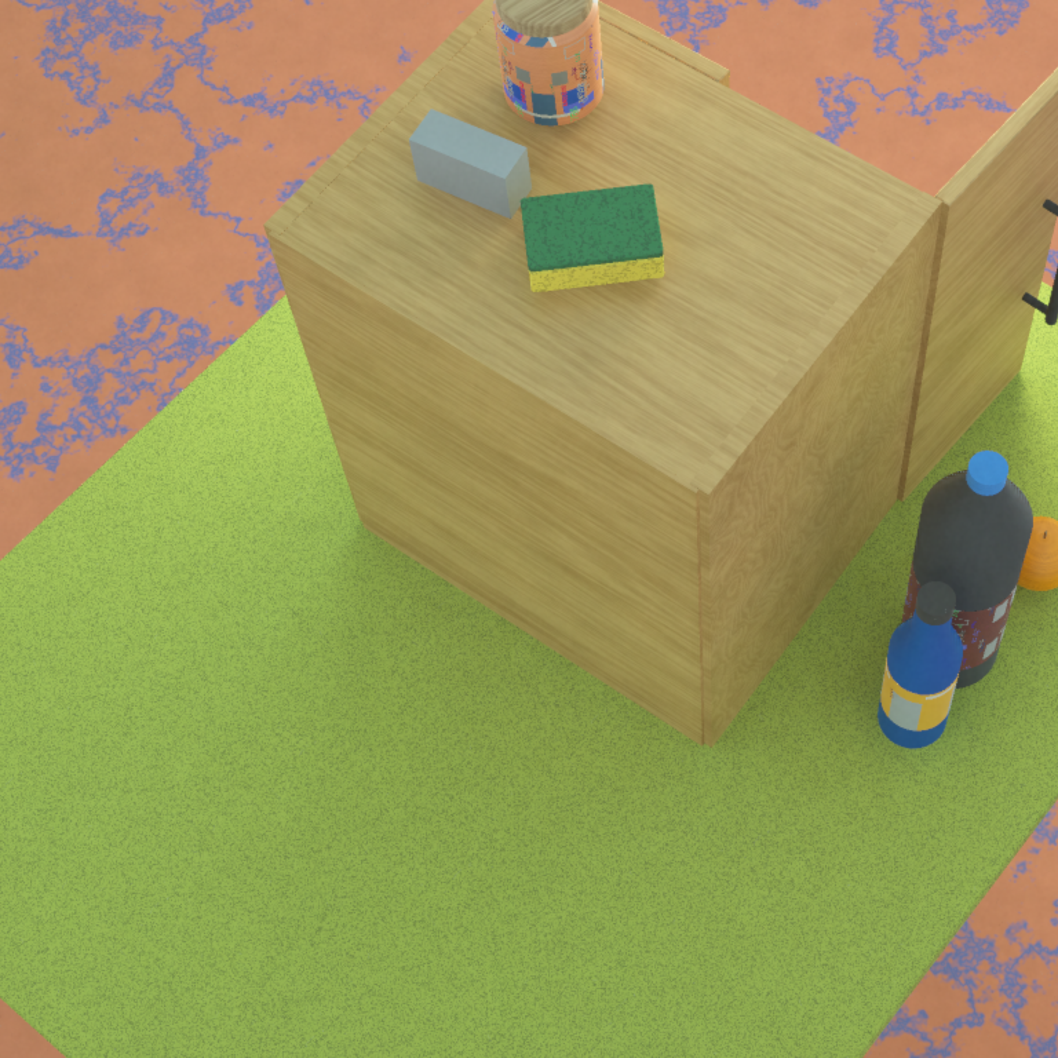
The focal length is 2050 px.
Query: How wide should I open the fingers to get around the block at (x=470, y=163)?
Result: 5 centimetres.
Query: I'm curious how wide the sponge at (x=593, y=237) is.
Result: 9 centimetres.
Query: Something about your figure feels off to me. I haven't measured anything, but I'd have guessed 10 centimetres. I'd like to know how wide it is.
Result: 9 centimetres.
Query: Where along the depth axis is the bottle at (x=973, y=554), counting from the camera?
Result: 158 centimetres.
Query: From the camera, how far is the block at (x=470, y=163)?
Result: 145 centimetres.
